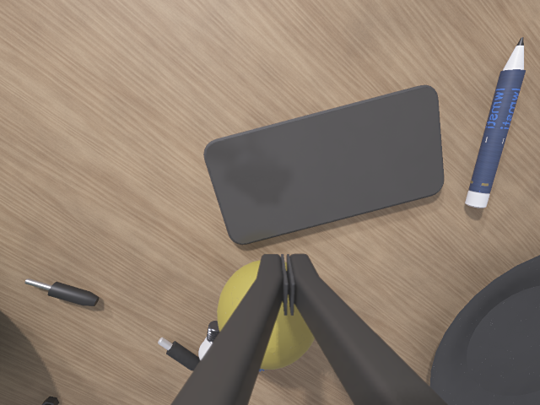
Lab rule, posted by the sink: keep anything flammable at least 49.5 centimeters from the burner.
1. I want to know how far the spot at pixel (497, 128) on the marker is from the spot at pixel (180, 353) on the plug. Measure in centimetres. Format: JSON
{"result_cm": 27.7}
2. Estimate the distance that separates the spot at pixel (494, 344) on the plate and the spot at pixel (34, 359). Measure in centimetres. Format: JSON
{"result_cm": 38.2}
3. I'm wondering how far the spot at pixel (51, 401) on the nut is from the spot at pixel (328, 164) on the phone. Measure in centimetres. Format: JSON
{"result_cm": 29}
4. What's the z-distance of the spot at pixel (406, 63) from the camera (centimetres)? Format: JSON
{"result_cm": 18.1}
